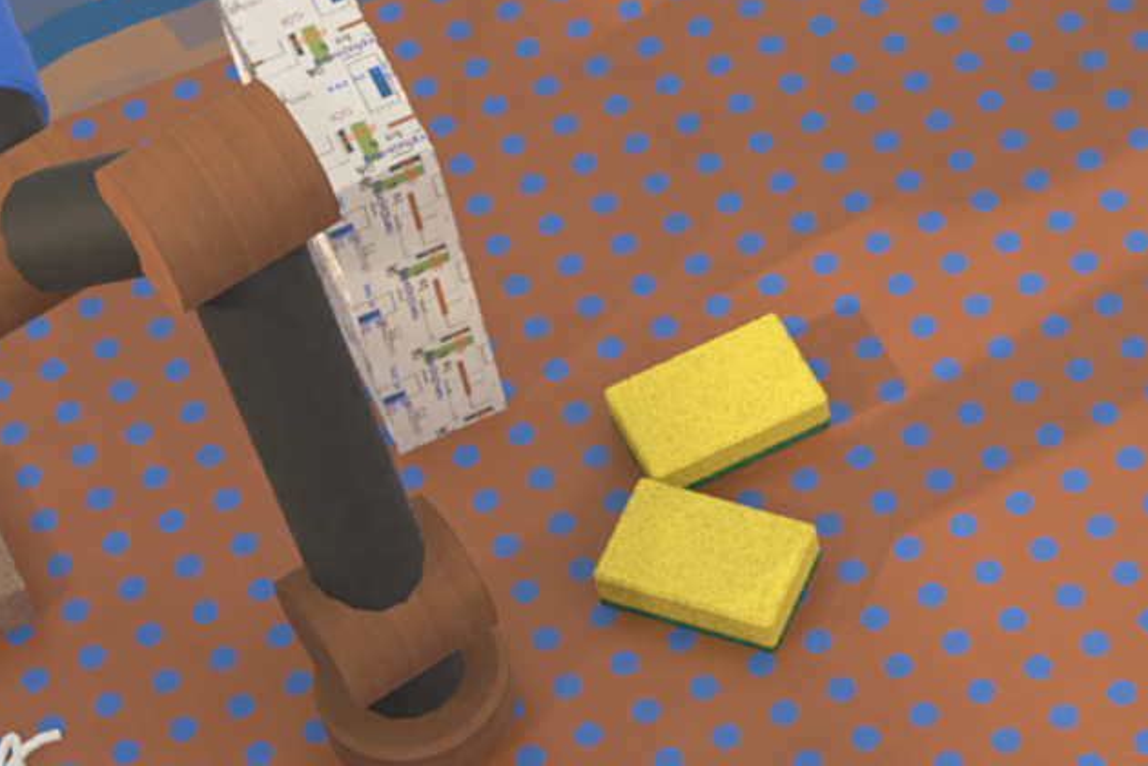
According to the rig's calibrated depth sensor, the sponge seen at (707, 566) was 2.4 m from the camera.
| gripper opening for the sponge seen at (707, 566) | 0.08 m |
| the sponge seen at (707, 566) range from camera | 2.4 m |
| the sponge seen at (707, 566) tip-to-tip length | 0.11 m |
